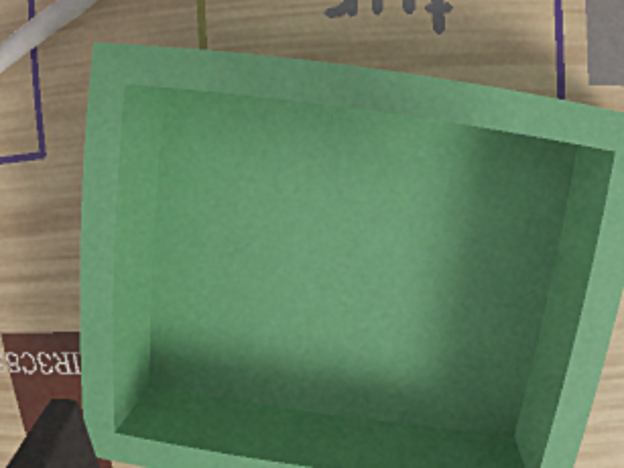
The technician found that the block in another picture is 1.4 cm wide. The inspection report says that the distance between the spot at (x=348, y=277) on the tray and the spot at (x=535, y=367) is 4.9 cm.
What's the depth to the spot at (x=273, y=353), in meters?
Depth: 0.157 metres.
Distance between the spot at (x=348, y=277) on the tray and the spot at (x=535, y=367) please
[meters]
The stated value is 0.049 metres.
